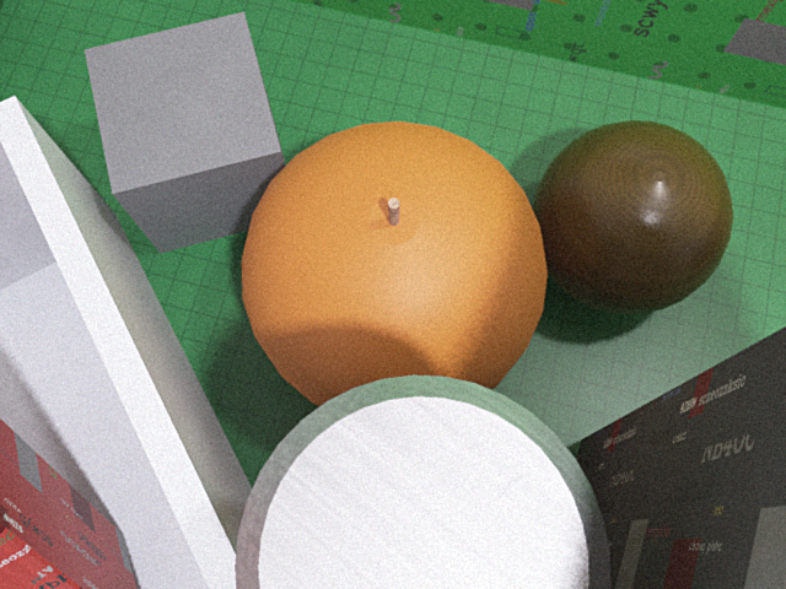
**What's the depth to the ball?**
211 mm.

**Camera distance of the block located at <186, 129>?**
226 mm.

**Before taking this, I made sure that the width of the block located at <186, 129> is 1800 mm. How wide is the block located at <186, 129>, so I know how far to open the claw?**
It looks closer to 48 mm, so I'd double-check that 1800 mm.

